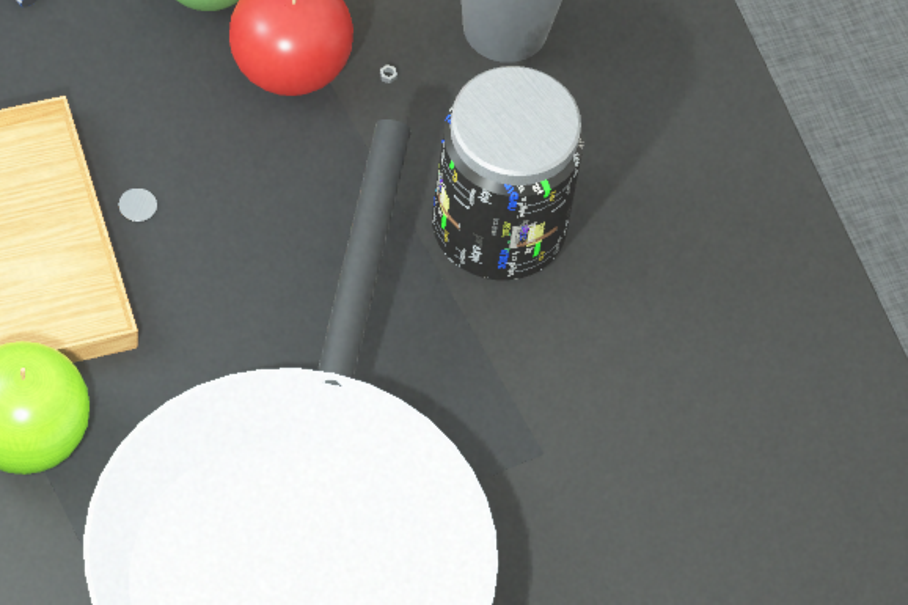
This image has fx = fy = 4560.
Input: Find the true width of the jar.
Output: 0.08m
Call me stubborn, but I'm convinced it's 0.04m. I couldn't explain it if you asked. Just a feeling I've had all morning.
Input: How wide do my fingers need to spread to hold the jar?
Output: 0.08m
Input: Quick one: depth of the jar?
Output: 2.69m
